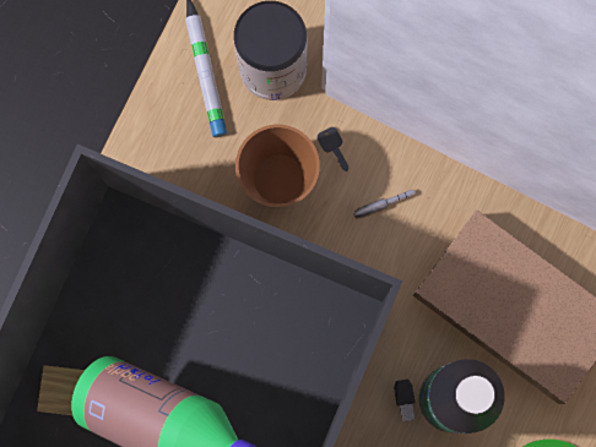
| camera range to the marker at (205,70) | 138cm. |
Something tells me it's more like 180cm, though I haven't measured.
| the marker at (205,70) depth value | 138cm. |
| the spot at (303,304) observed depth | 136cm. |
